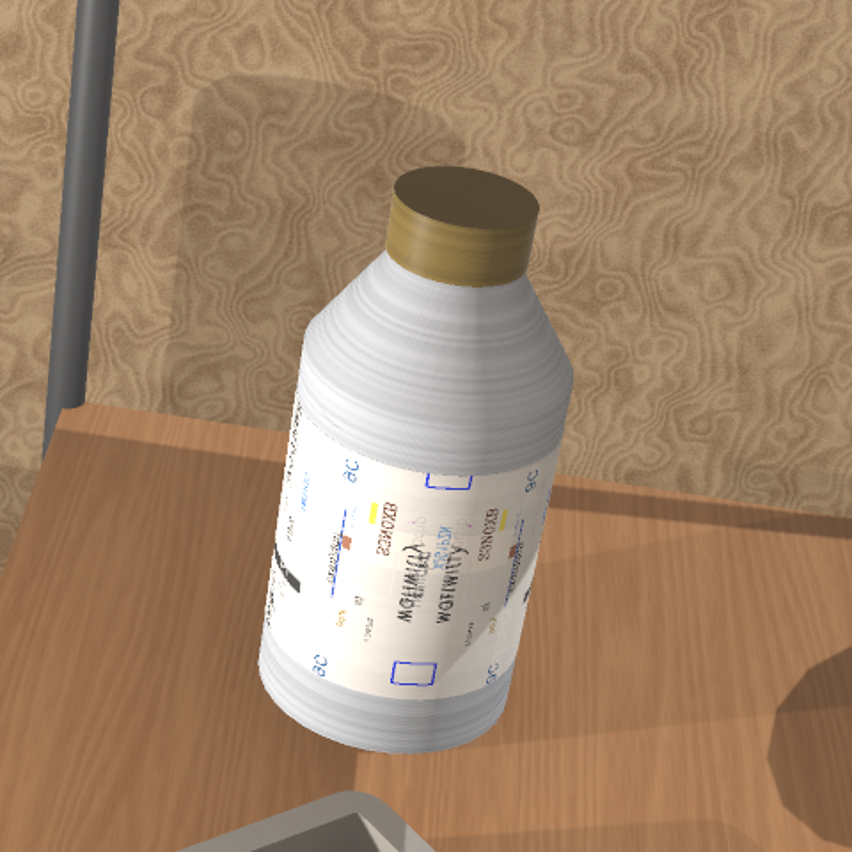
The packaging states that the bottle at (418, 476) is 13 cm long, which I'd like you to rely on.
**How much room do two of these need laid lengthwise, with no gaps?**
26 cm.

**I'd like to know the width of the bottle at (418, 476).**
~5.7 cm.

